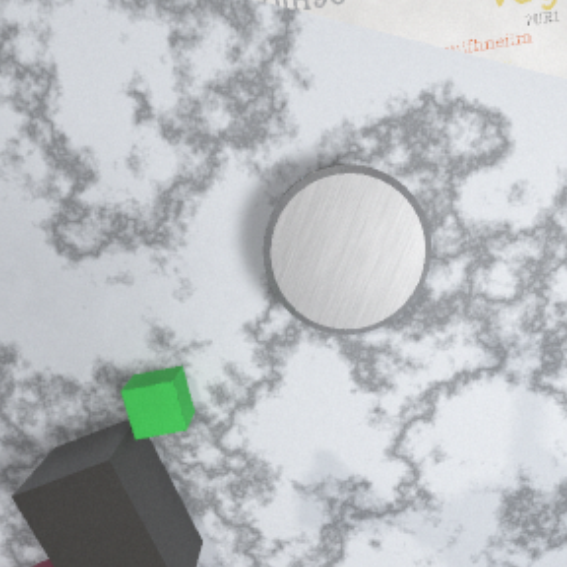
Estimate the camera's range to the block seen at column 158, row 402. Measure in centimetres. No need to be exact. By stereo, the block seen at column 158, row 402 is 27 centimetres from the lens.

27 centimetres

